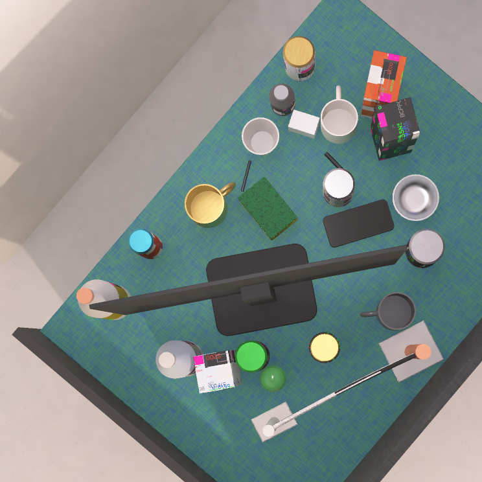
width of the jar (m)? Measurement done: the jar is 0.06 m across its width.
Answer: 0.06 m
